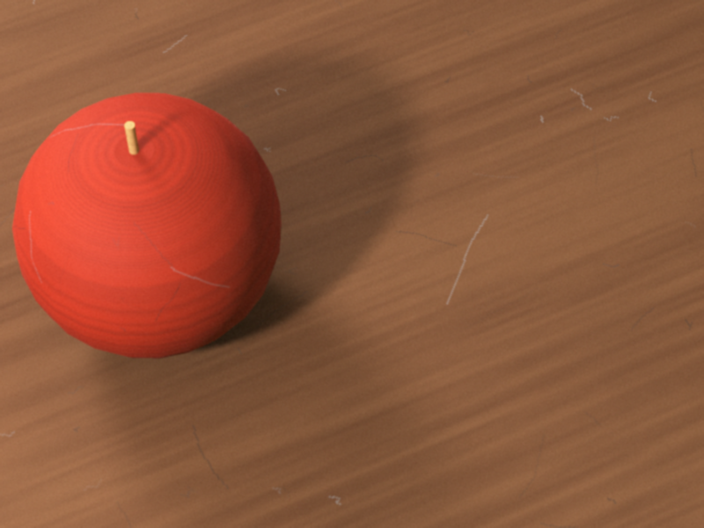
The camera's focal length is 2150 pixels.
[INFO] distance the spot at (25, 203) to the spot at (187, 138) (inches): 1.7
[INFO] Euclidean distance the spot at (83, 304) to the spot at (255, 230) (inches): 1.9
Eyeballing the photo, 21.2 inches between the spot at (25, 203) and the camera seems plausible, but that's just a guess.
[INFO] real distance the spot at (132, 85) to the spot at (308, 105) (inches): 2.1
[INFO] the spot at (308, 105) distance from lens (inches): 24.6
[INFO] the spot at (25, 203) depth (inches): 21.4
